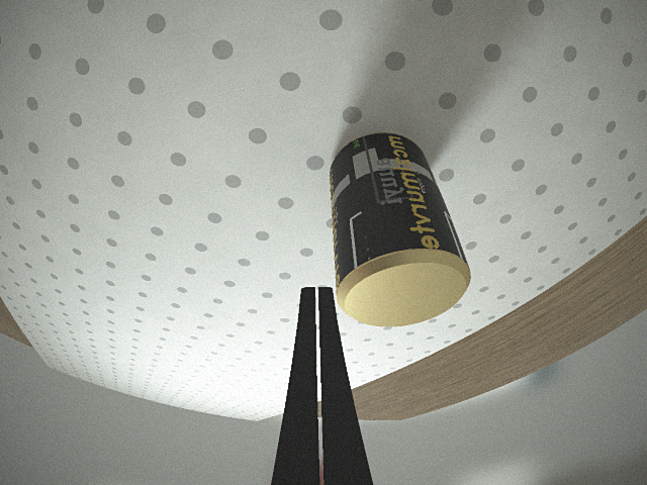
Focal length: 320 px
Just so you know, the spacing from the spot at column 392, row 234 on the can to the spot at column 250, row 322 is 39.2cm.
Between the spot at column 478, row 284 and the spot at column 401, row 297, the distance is 30.7cm.
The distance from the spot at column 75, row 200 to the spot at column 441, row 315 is 55.9cm.
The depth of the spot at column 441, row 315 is 51.4cm.
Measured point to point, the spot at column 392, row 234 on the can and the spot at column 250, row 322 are 39.2cm apart.
